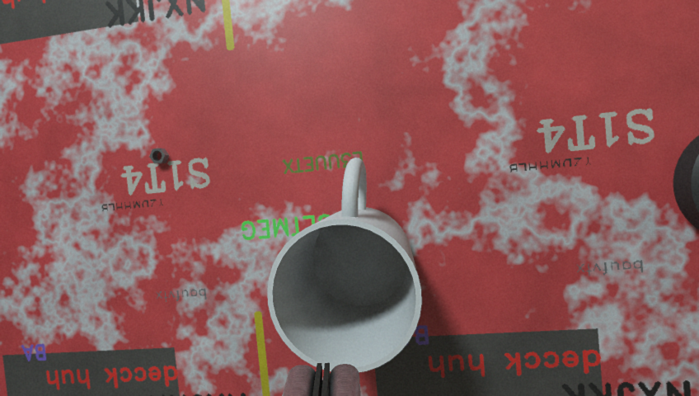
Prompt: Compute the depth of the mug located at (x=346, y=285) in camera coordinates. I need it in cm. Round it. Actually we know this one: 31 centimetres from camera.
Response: 31 centimetres

